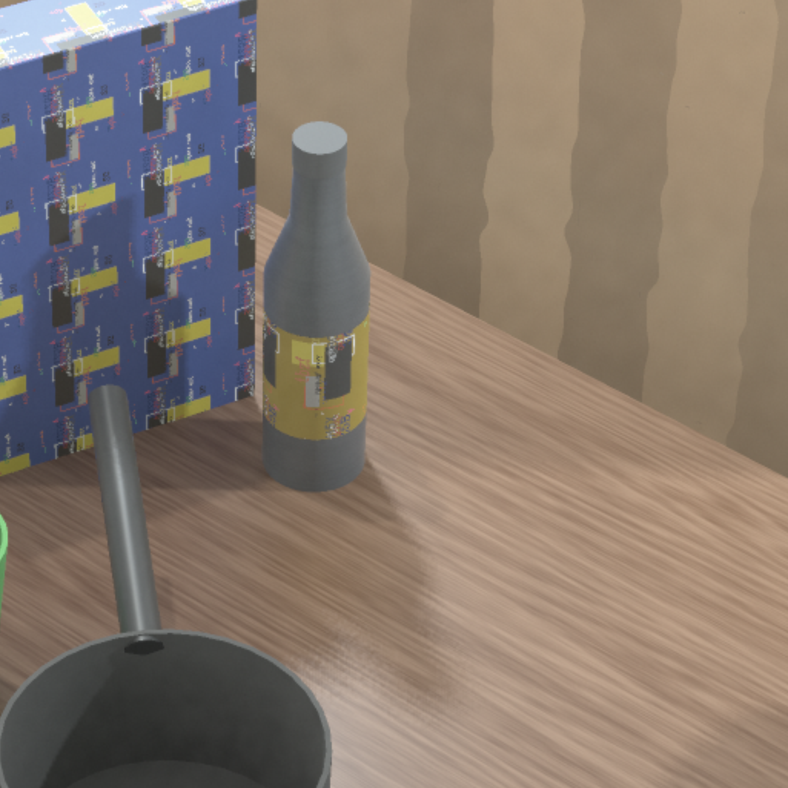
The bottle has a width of 0.2ft.
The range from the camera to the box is 7ft.
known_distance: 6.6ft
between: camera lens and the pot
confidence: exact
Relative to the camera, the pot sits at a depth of 6.6ft.
